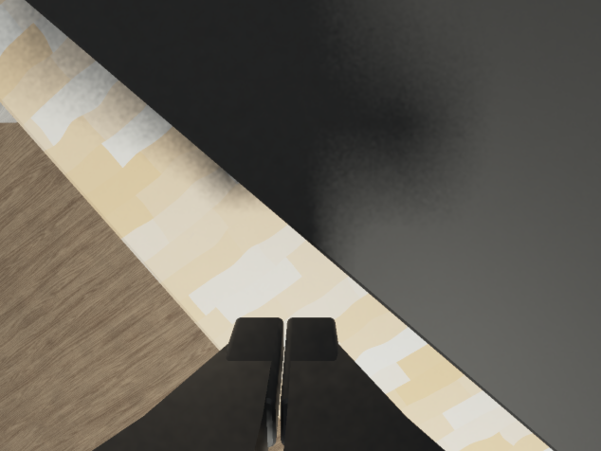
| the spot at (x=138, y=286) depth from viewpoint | 108.1 cm. |
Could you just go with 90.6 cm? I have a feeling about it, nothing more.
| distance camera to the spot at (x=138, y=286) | 108.1 cm. |
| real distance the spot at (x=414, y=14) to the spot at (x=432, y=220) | 3.7 cm. |
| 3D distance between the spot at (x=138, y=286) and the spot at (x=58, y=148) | 104 cm. |
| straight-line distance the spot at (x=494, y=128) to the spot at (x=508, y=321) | 4 cm. |
